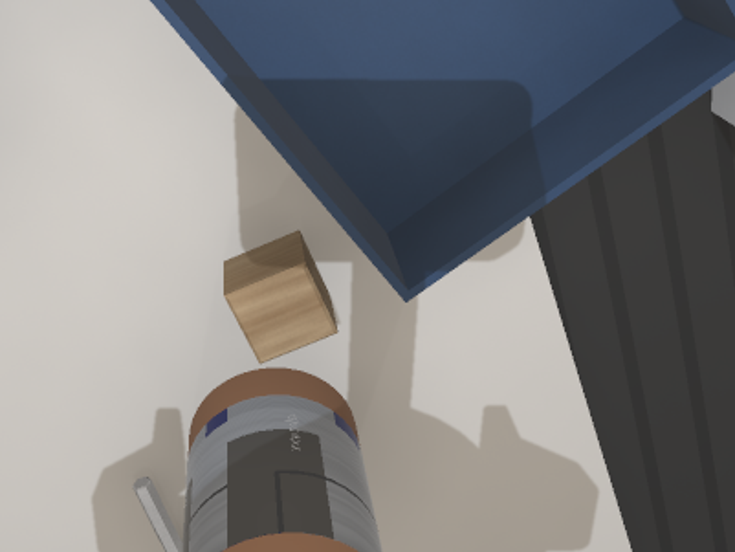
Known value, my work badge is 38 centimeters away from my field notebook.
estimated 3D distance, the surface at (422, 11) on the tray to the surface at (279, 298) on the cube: 8.1 centimeters.
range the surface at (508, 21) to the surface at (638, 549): 19.3 centimeters.
